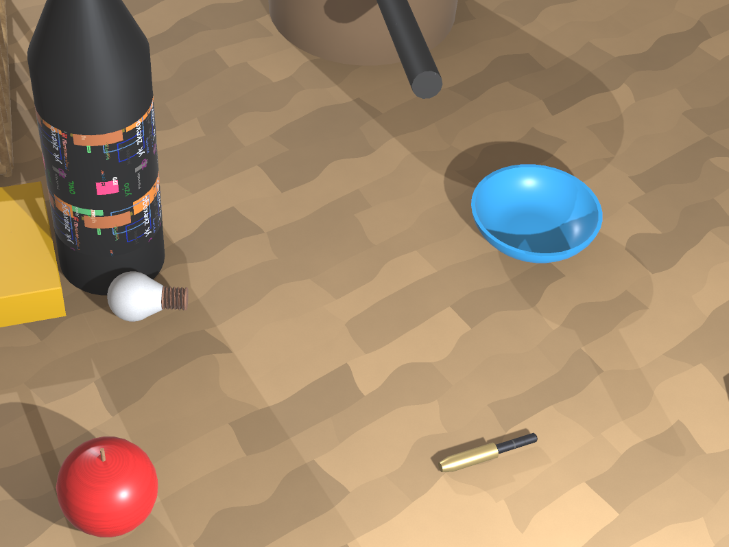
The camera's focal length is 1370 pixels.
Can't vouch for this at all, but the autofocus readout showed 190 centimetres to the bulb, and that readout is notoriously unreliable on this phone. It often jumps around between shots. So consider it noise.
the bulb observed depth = 93 centimetres
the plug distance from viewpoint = 87.6 centimetres
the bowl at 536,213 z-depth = 103.2 centimetres
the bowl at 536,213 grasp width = 9.5 centimetres
